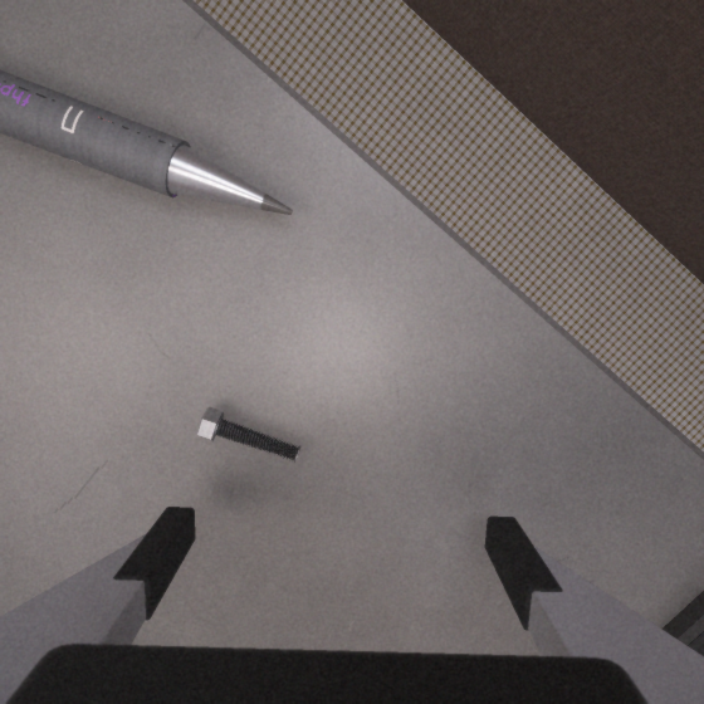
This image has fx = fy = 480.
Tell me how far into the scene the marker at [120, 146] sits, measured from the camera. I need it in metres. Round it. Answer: Approximately 0.11 meters.
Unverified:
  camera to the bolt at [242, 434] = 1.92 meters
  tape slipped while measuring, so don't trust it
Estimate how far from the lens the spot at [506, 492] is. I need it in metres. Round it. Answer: Approximately 0.13 meters.
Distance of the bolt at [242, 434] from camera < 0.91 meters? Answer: yes
